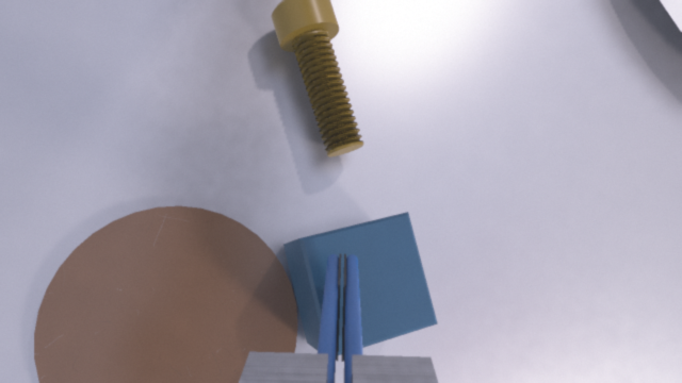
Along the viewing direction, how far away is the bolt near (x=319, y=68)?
Maybe 0.192 m.
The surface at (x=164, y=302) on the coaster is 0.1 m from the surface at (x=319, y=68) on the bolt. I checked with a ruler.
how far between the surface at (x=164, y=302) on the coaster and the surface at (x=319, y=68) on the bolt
It comes to 0.1 m.
